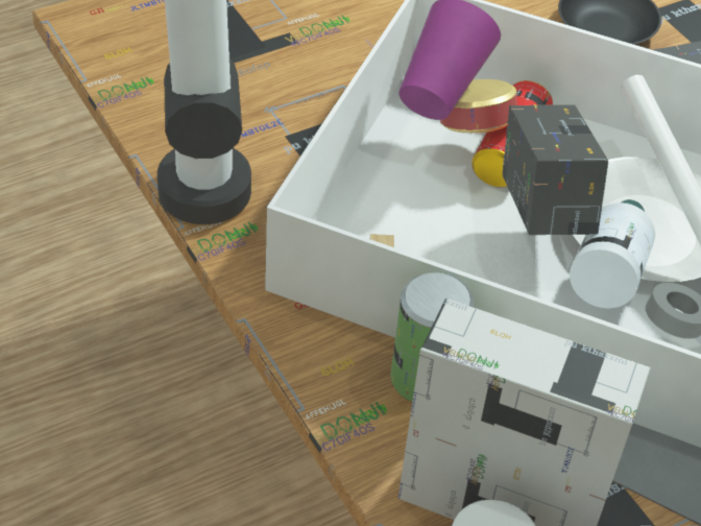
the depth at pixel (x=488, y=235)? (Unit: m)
1.47 m
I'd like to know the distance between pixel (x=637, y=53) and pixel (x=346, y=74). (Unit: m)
0.34 m
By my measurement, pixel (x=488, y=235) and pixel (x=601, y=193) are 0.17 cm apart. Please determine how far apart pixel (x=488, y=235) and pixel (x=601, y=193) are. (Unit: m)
That 0.17 cm doesn't fit this picture. I'd estimate 0.17 m.
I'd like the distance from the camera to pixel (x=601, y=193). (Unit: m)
1.33 m
